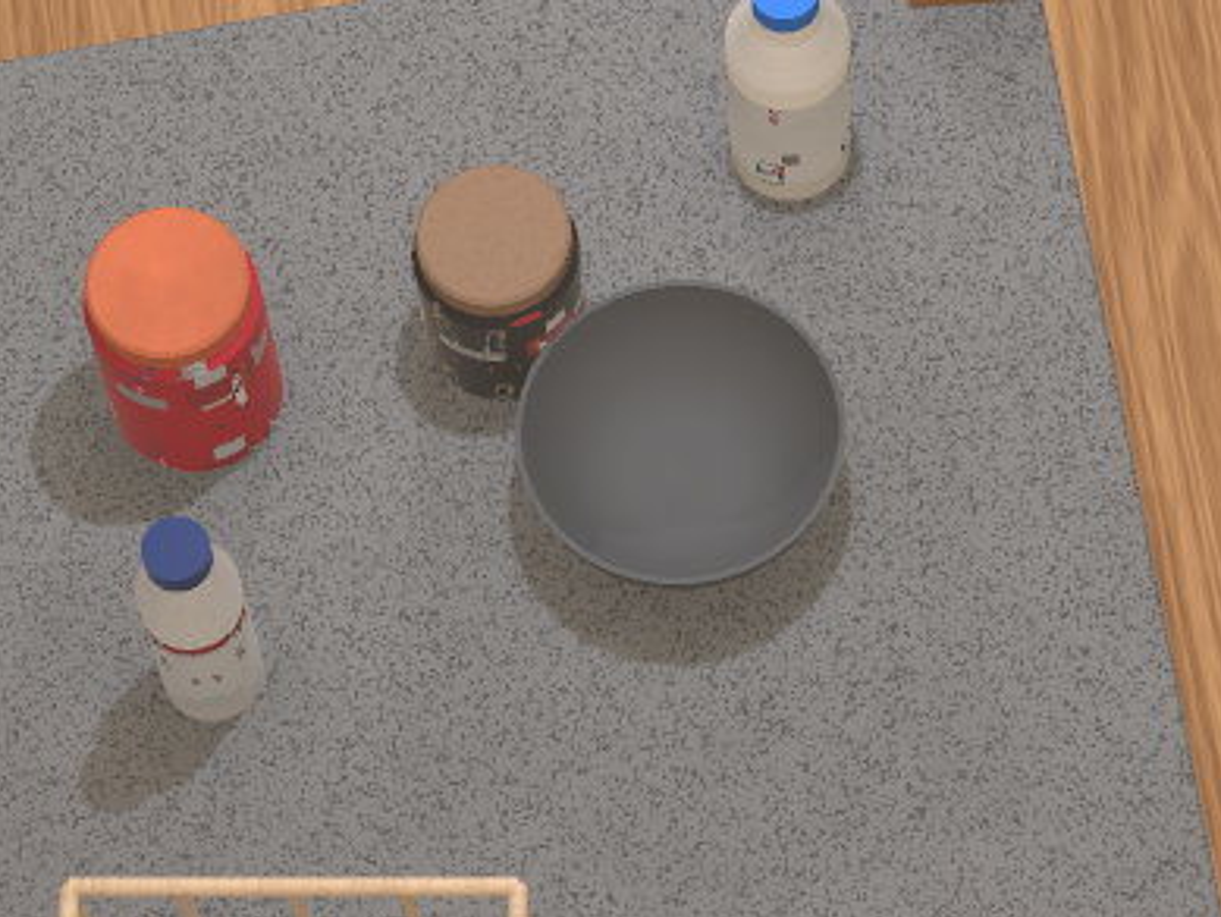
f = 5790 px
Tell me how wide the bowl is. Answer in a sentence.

The span of the bowl from edge to edge is 0.14 meters.

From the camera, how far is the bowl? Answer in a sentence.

Measured from the camera, the bowl is 2.63 meters away.

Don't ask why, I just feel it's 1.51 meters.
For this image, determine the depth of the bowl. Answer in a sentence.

The distance from the camera to the bowl is 2.63 meters.

